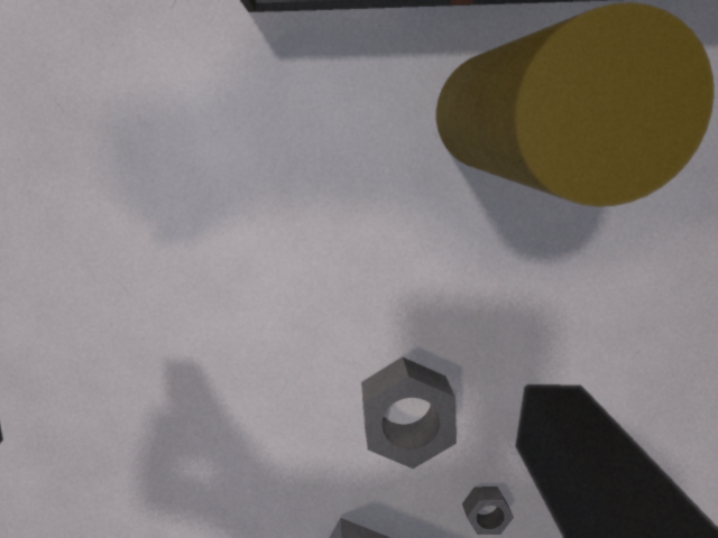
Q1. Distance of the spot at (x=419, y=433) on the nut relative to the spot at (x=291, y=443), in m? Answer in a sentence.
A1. A straight line from the spot at (x=419, y=433) on the nut to the spot at (x=291, y=443) would be 0.04 meters long.

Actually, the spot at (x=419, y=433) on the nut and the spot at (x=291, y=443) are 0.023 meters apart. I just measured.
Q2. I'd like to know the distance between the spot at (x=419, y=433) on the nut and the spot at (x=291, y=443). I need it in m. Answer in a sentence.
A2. The Euclidean distance from the spot at (x=419, y=433) on the nut to the spot at (x=291, y=443) measures 0.023 meters.

